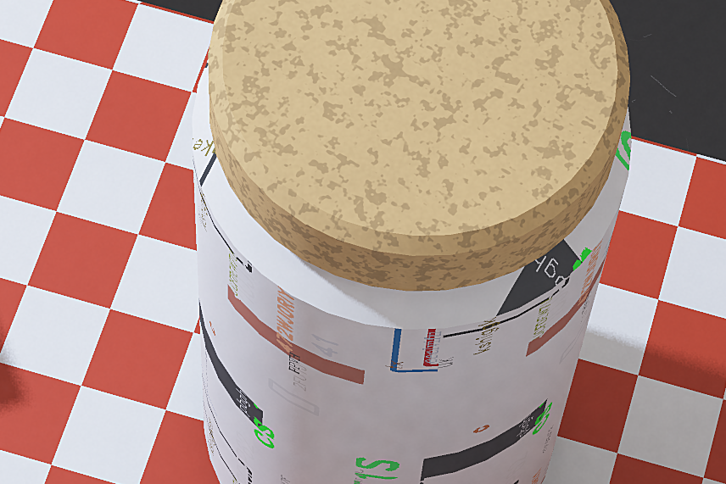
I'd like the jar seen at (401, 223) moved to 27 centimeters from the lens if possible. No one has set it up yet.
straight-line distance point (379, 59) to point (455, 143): 1.6 centimeters
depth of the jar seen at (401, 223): 34.7 centimeters
